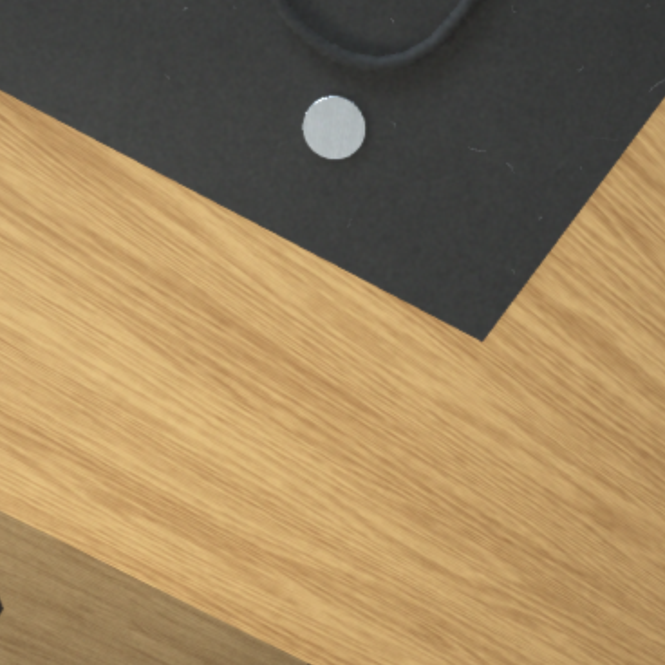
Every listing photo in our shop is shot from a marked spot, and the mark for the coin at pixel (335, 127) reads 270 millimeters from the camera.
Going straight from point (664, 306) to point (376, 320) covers 119 millimeters.
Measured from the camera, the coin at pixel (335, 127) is 270 millimeters away.
